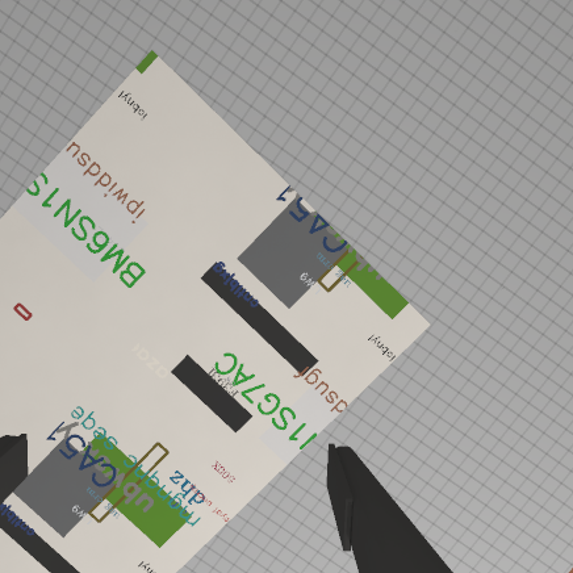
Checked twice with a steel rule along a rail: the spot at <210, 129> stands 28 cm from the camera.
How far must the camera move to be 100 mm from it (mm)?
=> 180 mm
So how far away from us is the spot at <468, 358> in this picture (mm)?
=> 301 mm
